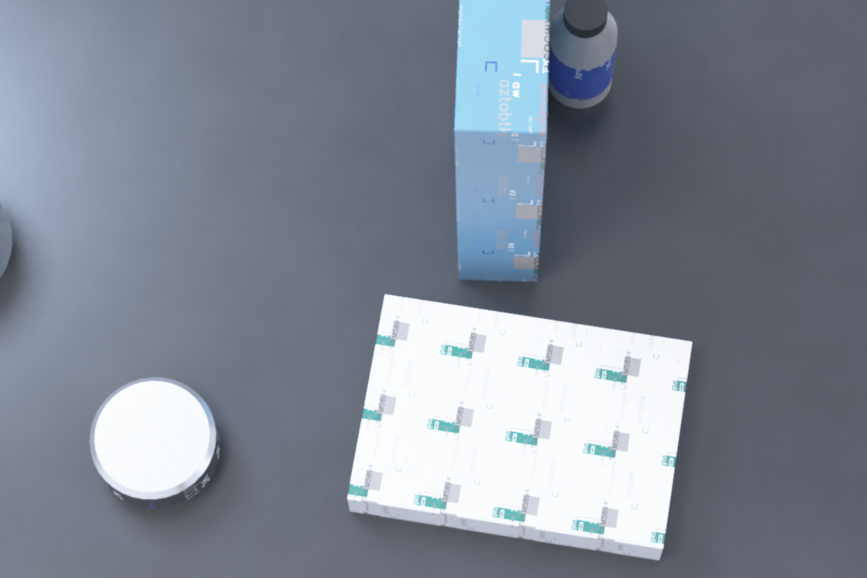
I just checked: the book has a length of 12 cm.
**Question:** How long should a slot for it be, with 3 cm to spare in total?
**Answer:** 15 cm

